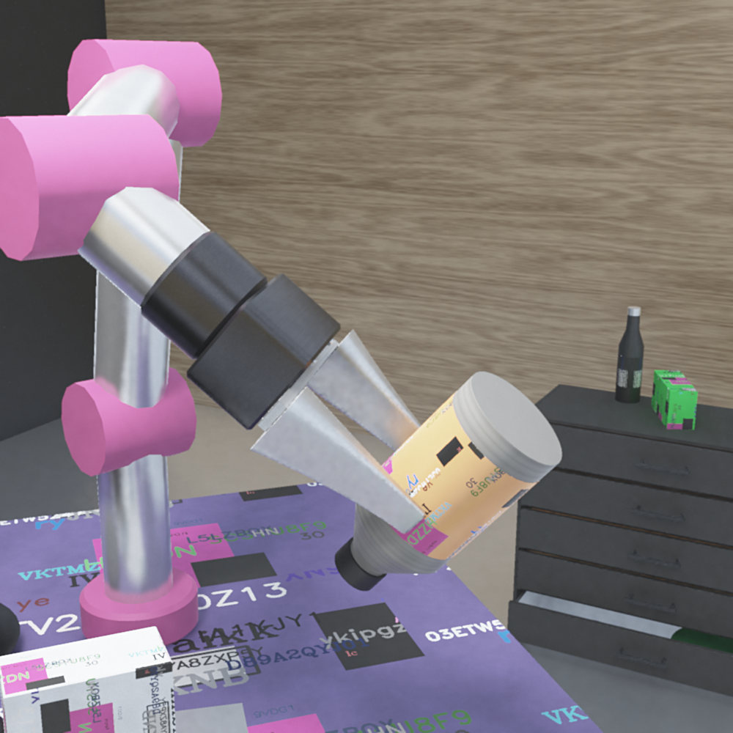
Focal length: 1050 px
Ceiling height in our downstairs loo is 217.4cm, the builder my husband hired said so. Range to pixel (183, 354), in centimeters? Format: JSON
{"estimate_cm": 430.5}
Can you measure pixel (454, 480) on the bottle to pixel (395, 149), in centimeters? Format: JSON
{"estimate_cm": 320.8}
